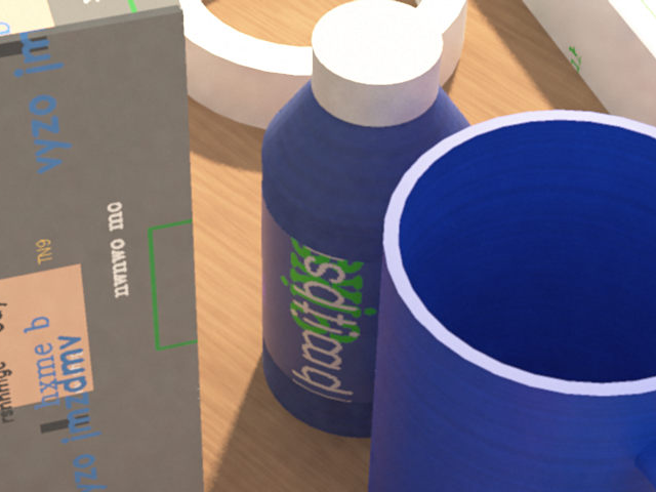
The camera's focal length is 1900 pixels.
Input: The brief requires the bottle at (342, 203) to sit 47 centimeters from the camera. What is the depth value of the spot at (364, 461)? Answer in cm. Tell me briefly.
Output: Approximately 49.8 centimeters.
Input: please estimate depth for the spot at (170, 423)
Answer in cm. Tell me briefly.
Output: Close to 35.9 centimeters.
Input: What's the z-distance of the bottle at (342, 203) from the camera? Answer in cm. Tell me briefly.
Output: About 44.5 centimeters from the camera.
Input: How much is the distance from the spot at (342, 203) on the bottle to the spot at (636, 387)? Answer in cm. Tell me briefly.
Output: Roughly 10.1 centimeters in a straight line.
